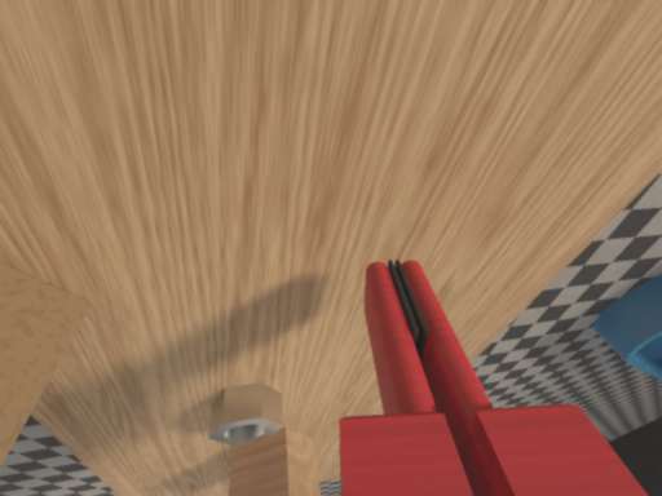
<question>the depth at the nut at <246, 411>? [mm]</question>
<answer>Approximately 139 mm.</answer>
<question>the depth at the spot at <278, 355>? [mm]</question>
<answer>Approximately 136 mm.</answer>
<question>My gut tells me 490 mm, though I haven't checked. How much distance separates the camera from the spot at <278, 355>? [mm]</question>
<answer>Approximately 136 mm.</answer>
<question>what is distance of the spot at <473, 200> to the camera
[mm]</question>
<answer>Approximately 94 mm.</answer>
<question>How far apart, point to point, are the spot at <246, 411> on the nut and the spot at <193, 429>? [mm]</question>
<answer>Approximately 63 mm.</answer>
